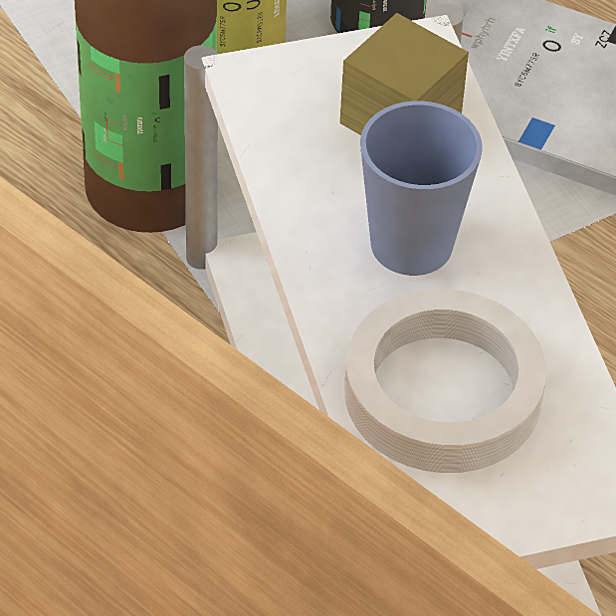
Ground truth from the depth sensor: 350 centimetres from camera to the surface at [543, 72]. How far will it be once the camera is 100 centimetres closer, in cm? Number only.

250

